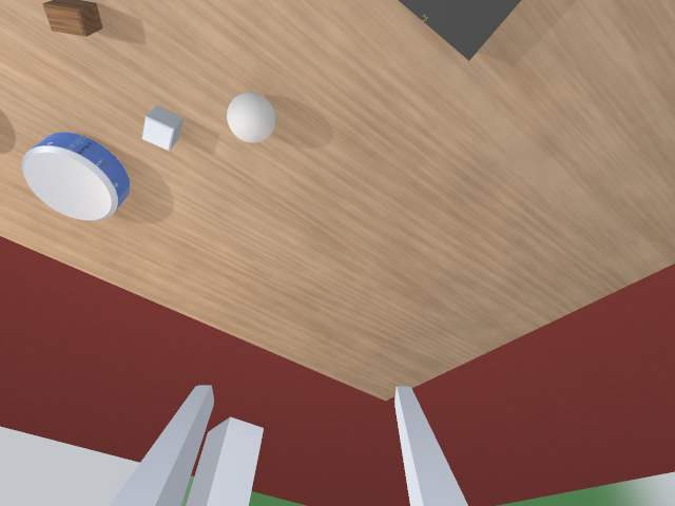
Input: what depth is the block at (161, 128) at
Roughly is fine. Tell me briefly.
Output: Estimated at 32 centimeters.
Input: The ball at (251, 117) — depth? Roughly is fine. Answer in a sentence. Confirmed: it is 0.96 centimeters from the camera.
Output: That 0.96 centimeters doesn't fit this picture. I'd estimate 30 centimeters.
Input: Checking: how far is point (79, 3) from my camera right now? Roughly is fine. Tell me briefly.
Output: About 27 centimeters.
